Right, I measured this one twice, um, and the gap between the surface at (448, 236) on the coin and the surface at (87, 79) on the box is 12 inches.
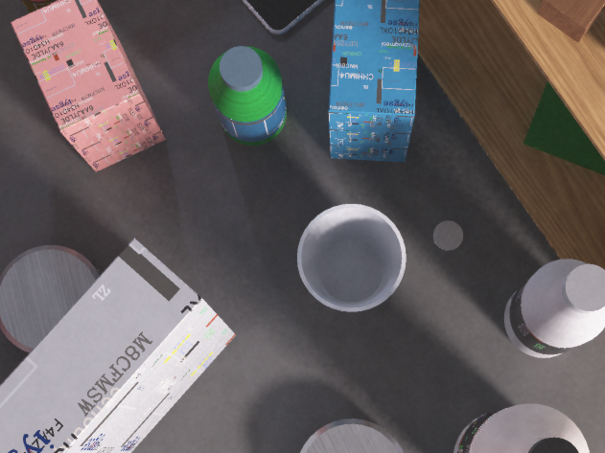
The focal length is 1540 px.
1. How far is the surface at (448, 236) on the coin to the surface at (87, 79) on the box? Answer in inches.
It's 12 inches, as stated.
